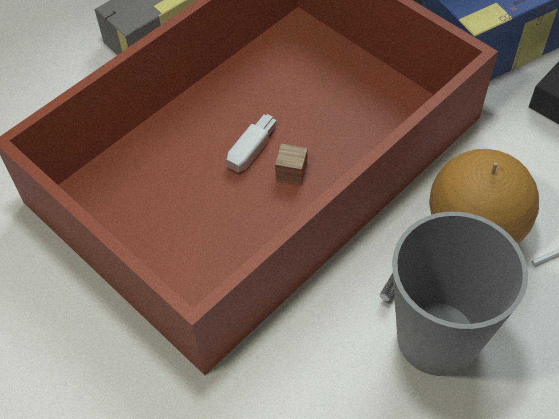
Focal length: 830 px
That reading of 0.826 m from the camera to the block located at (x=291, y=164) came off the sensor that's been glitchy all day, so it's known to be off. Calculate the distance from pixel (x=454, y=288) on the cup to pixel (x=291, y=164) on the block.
0.15 m.
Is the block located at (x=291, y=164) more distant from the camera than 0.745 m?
No.
